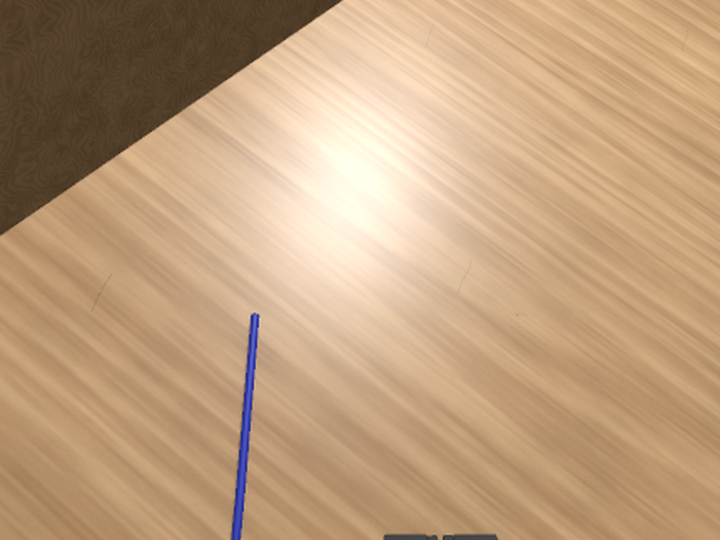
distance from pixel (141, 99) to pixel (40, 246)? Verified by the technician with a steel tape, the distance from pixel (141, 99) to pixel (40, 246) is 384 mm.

384 mm

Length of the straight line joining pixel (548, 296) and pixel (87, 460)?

221 mm

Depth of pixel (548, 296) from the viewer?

402 mm

